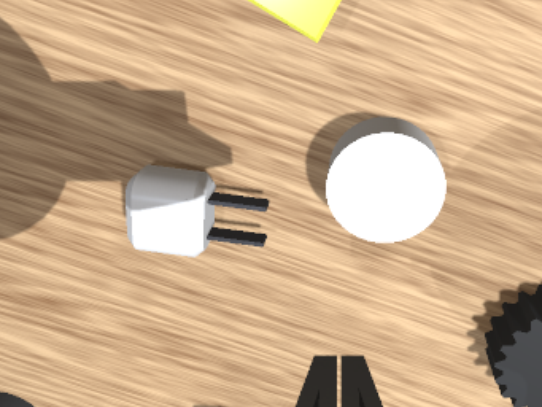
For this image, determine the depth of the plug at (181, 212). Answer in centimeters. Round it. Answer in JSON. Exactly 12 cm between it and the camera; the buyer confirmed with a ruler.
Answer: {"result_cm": 12}
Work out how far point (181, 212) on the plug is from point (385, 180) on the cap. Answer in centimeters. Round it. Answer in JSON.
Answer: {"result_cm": 4}
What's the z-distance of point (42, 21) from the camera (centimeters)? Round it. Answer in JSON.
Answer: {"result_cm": 12}
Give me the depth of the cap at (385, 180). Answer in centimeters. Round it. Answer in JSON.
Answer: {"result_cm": 11}
